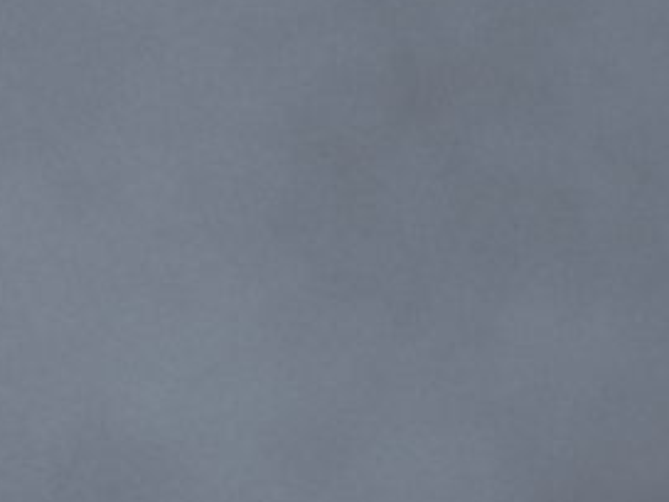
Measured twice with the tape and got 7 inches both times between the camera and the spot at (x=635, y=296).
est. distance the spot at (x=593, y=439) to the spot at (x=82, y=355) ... 3 inches
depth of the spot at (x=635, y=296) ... 7 inches
